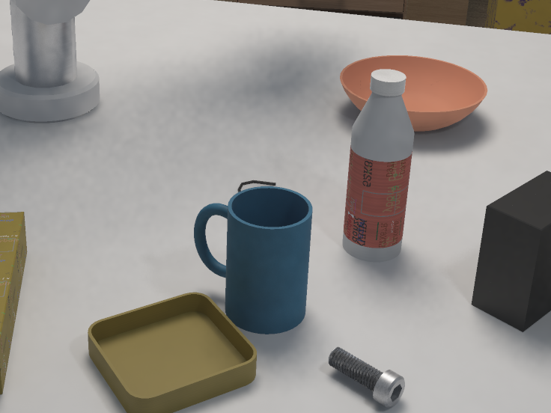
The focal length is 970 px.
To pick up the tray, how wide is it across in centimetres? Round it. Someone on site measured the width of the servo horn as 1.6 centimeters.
11 centimeters

